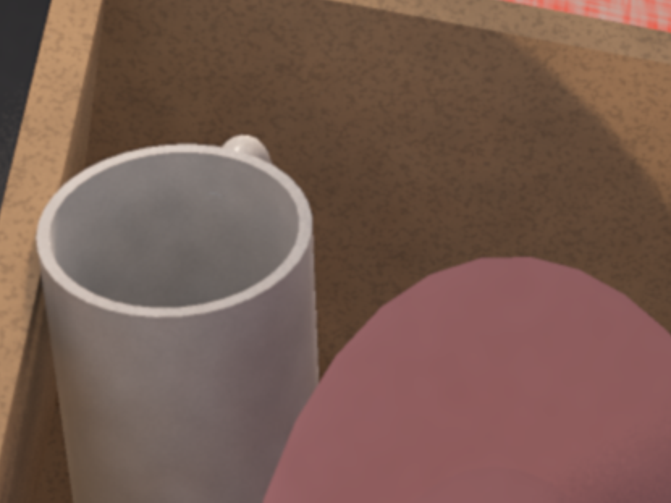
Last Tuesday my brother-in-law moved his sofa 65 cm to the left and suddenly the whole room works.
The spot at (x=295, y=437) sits 50 cm from the camera.
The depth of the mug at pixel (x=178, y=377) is 56.3 cm.
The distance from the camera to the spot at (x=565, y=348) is 59 cm.
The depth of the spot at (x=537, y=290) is 57.8 cm.
